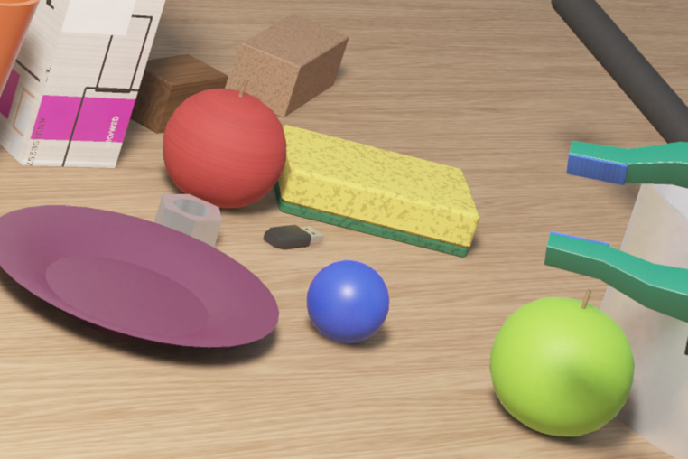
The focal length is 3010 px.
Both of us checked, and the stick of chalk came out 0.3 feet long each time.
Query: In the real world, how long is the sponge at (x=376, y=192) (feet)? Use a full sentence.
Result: The span of the sponge at (x=376, y=192) along its longest direction is 0.4 feet.
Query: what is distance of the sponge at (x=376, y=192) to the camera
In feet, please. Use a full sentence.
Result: The sponge at (x=376, y=192) has a depth from the camera of 5.6 feet.
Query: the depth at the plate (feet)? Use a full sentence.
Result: The plate sits 5.1 feet from the camera.
